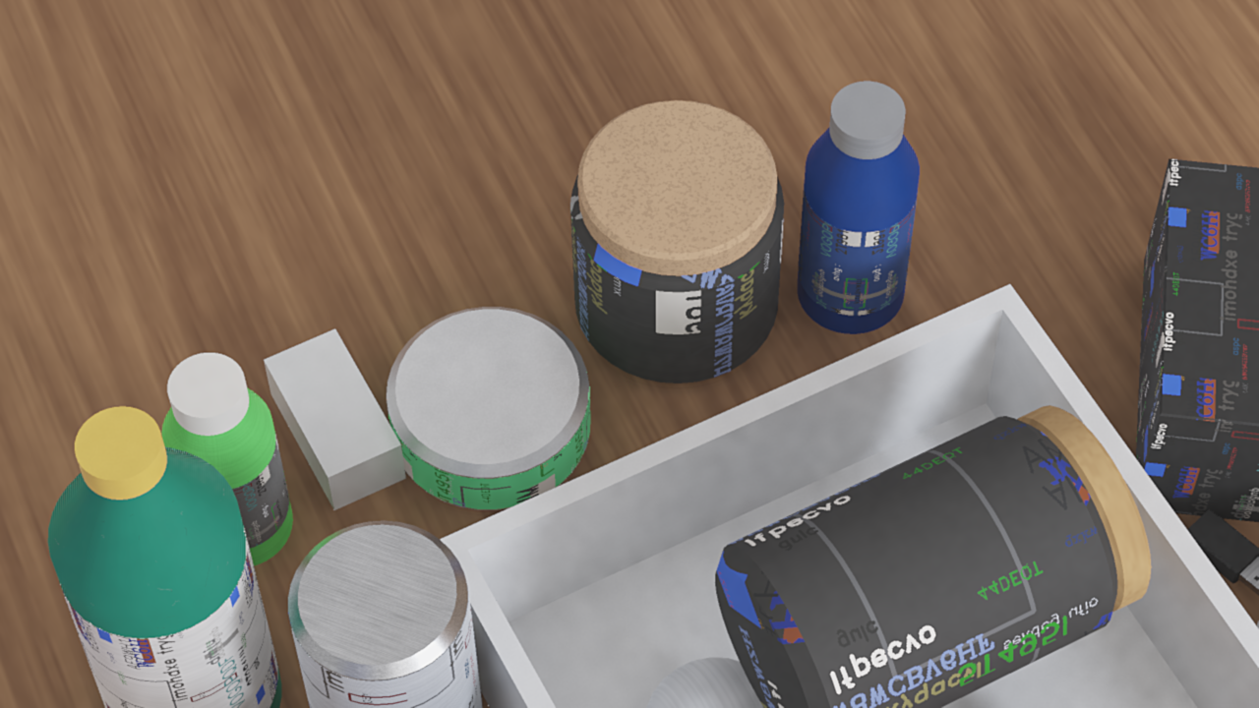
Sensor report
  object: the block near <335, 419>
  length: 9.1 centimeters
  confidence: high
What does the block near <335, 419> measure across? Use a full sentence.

The block near <335, 419> measures 4.7 centimeters across.

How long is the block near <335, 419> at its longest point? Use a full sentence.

The true length of the block near <335, 419>, not its pixel size, is 9.1 centimeters.

